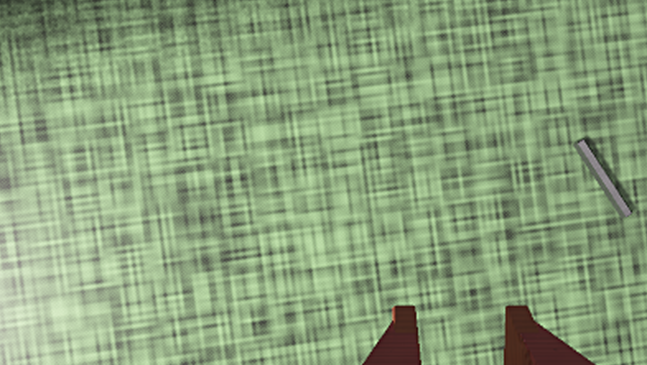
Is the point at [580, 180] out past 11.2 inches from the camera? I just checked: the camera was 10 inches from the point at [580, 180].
nope
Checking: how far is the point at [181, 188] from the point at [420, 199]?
approx. 3.4 inches
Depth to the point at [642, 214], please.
approx. 10 inches
